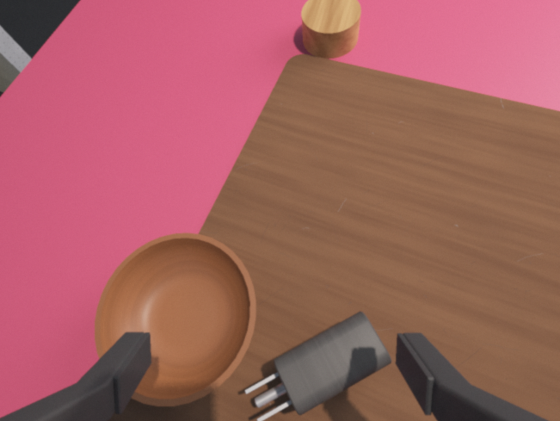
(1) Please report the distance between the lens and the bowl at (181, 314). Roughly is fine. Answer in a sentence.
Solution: The bowl at (181, 314) is at a depth of 0.2 m.
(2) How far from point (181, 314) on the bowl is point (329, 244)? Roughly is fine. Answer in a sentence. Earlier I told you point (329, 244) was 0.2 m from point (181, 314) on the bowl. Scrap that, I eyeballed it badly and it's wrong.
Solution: Point (181, 314) on the bowl and point (329, 244) are 0.09 m apart.
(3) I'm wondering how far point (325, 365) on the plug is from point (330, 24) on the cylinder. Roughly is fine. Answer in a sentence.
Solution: A string stretched from point (330, 24) on the cylinder to point (325, 365) on the plug would measure 0.22 m.
